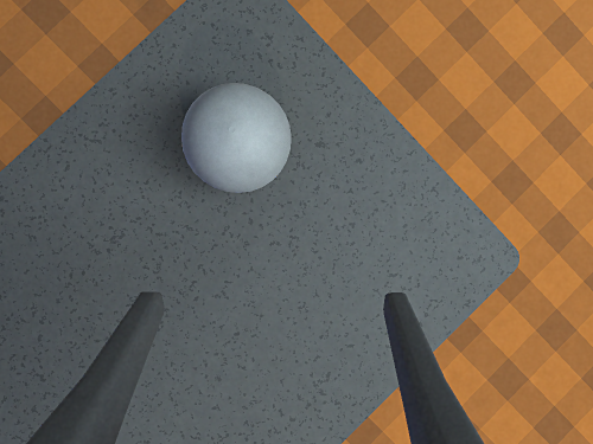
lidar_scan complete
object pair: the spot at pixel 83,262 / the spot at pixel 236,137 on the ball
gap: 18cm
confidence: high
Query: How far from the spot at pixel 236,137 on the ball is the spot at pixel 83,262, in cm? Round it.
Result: 18cm
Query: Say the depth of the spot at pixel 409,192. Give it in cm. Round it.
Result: approximately 36cm
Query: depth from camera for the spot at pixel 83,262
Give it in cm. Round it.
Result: approximately 35cm
